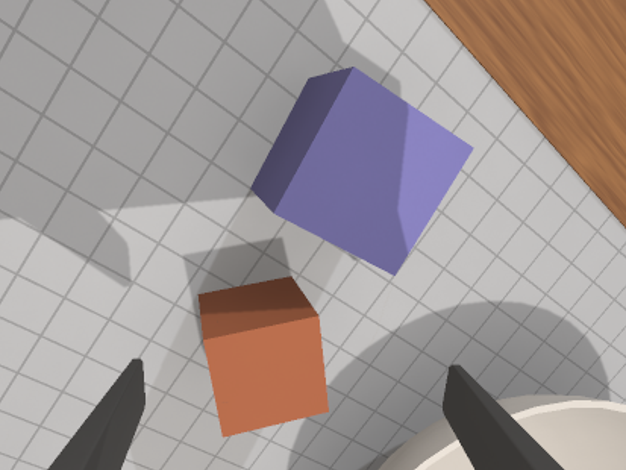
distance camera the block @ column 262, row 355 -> 13.4 cm
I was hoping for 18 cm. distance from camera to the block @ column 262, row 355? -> 13.4 cm
